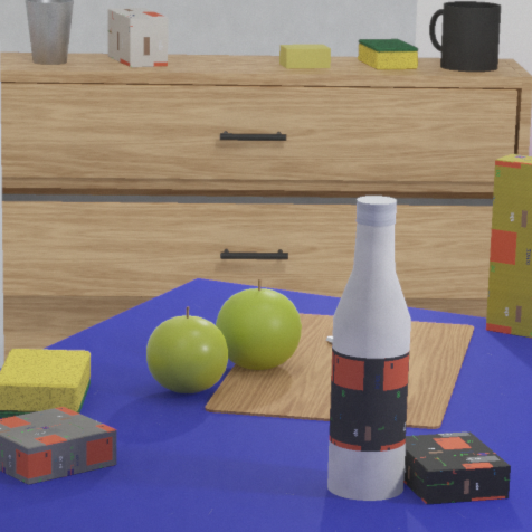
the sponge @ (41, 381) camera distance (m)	1.9
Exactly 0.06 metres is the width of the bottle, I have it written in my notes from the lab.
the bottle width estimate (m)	0.06
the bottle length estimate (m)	0.24
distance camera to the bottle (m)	1.72
